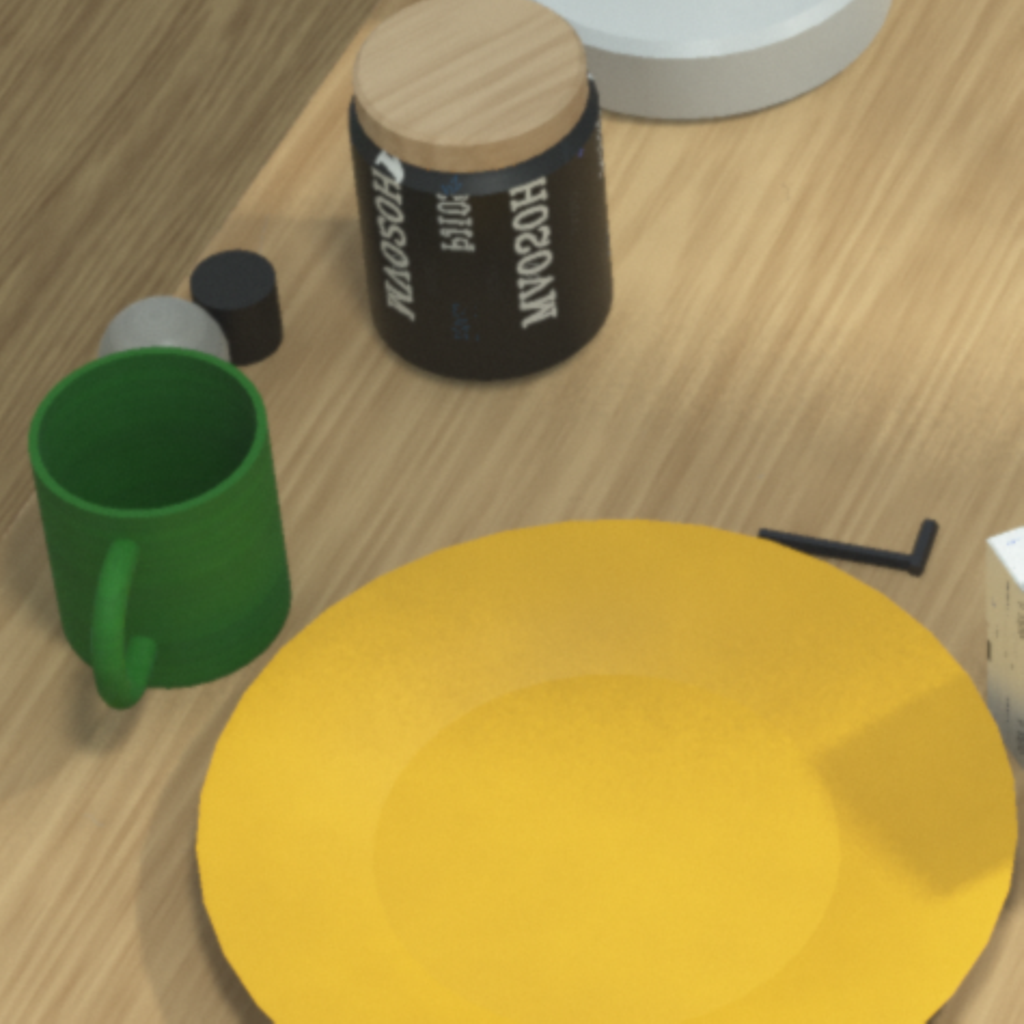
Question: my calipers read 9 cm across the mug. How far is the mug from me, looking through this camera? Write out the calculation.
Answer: Real size: about 9.0 cm, as given
Opposite edges: (46, 544), (279, 500)
Apparent size = sqrt((279 - 46)^2 + (544 - 500)^2) = 237 px
Focal length: about 5000 px
Distance from the camera = focal length * real size / apparent size = 5000 * 9.0 / 237 = 189.9 cm
